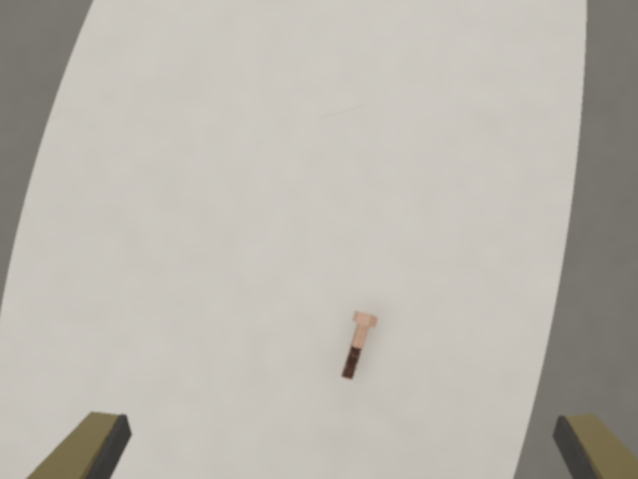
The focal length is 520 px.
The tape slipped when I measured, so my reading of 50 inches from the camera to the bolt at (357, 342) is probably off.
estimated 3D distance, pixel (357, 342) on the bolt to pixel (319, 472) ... 2.1 inches
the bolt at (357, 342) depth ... 7.2 inches
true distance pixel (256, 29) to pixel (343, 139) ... 2.7 inches
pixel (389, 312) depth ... 7.4 inches
